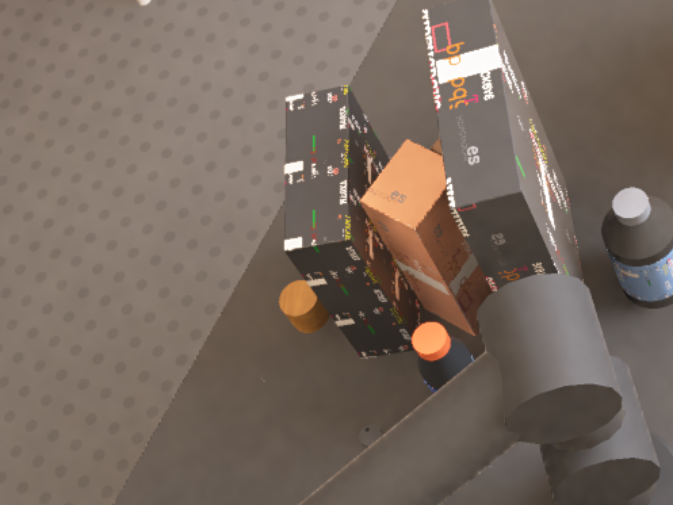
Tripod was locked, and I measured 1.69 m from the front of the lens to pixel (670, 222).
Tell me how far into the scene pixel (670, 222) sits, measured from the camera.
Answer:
1.69 m
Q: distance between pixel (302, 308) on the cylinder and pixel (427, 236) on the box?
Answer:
~0.26 m
